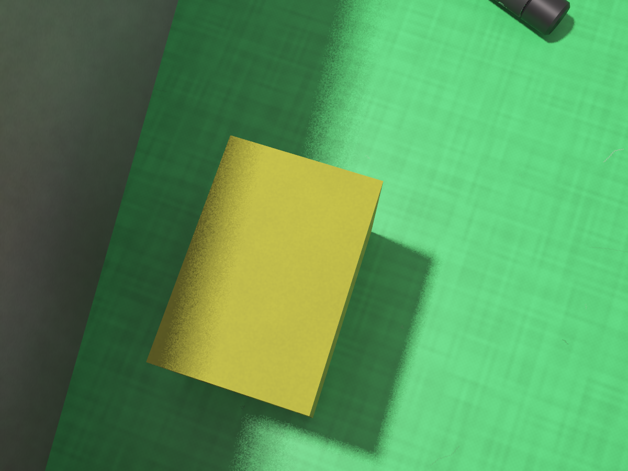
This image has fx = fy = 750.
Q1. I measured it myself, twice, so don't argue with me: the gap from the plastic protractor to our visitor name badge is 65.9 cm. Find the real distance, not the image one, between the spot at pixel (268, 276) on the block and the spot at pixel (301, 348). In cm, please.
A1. Around 2 cm.

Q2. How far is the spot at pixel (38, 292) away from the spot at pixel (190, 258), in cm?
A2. Estimated: 4.3 cm.

